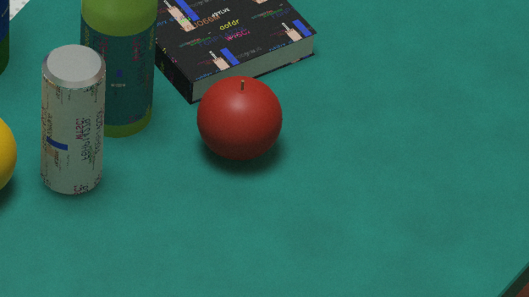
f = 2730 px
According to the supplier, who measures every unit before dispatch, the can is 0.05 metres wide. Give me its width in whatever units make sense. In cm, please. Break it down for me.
True size ≈ 5.0 cm (as stated)
No estimate is needed, so the answer is 5.0 cm.
